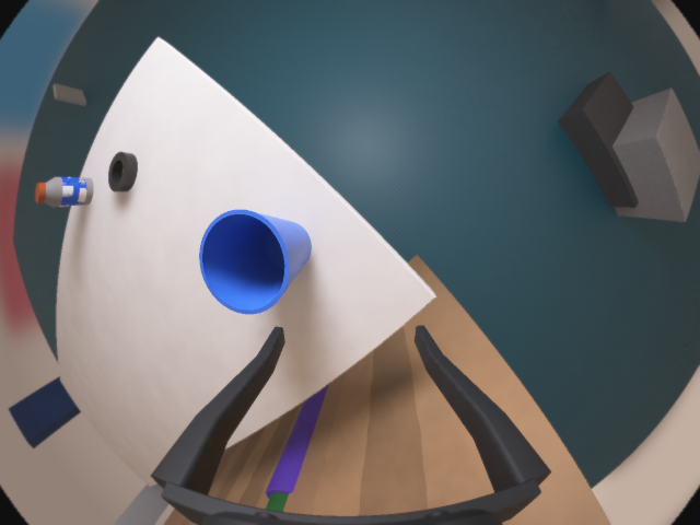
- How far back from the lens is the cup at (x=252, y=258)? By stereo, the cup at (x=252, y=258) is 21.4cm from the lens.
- 21.4cm
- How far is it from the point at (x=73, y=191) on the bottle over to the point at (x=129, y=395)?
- 39.9cm
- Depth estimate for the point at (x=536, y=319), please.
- 100.1cm
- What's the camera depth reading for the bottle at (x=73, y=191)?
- 22.3cm
